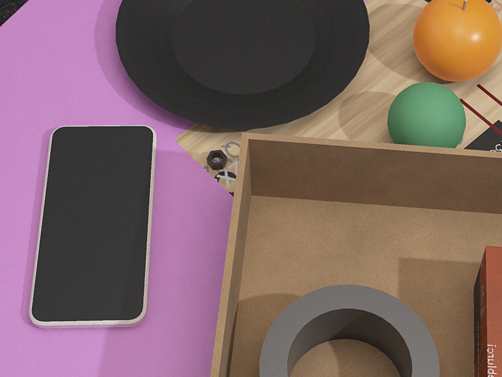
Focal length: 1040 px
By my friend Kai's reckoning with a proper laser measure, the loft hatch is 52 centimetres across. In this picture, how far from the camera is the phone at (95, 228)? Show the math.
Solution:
Physical size: about 7.7 cm
Edge pixels: (39, 223), (151, 230)
Size in the image = sqrt((151 - 39)^2 + (230 - 223)^2) = 112 px
Distance = focal length * physical size / size in the image = 1040 * 7.7 / 112 = 71.5 cm
